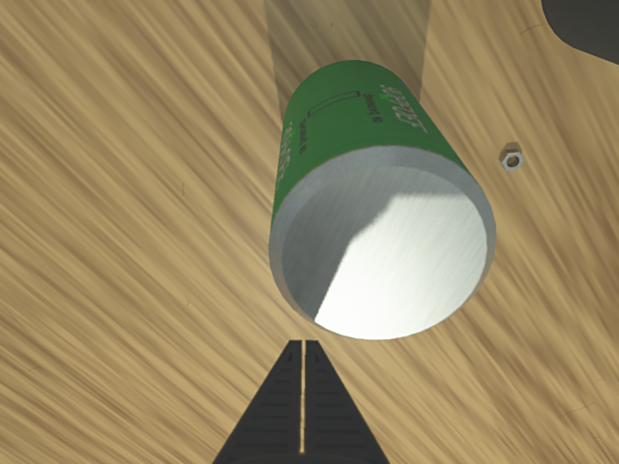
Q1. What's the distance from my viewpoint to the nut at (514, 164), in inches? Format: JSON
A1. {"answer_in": 10.1}

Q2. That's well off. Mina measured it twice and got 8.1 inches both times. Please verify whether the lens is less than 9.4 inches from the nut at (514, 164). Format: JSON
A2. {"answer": true}

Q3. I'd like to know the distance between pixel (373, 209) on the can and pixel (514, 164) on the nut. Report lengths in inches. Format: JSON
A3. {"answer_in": 4.8}

